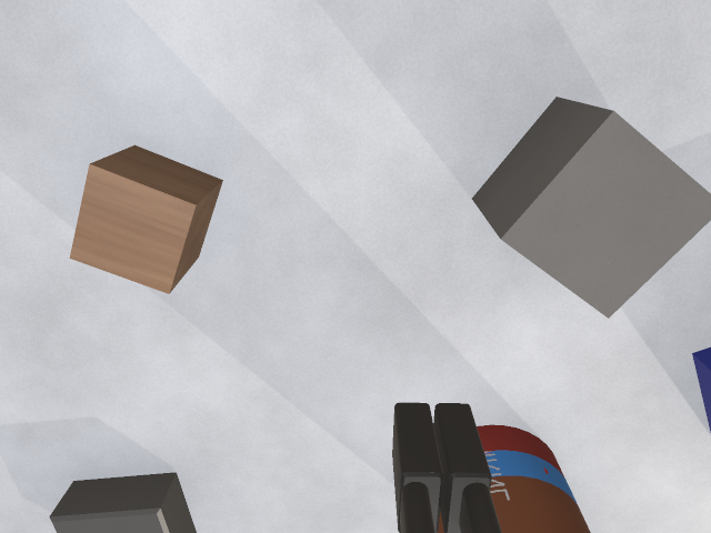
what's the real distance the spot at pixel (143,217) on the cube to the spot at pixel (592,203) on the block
About 126 mm apart.
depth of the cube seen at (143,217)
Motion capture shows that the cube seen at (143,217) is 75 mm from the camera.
That's given as 75 mm.
